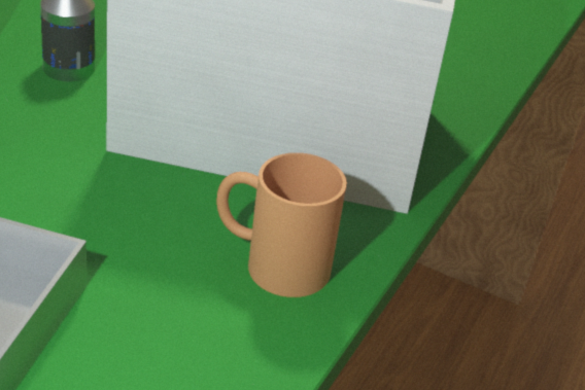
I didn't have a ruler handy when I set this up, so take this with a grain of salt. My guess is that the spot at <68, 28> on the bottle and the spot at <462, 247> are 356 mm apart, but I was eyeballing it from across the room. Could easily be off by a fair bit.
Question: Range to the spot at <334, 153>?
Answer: 967 mm

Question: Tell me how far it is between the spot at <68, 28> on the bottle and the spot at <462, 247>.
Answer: 1216 mm

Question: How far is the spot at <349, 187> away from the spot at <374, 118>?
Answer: 83 mm

